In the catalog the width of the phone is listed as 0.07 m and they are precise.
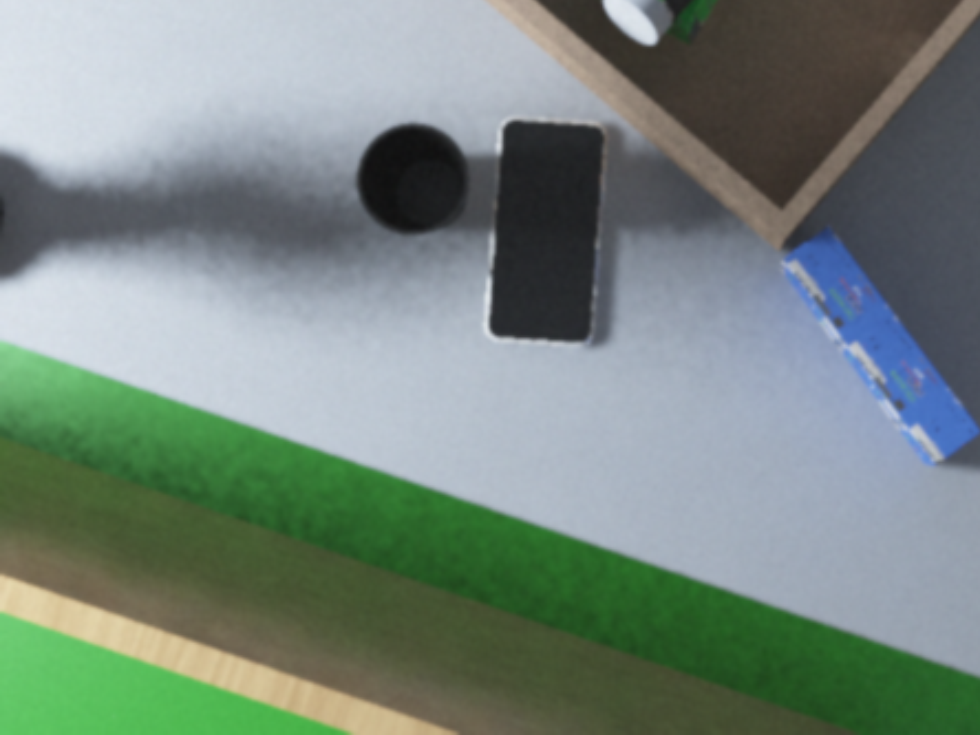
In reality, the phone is 0.07 m wide.
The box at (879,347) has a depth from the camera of 1.7 m.
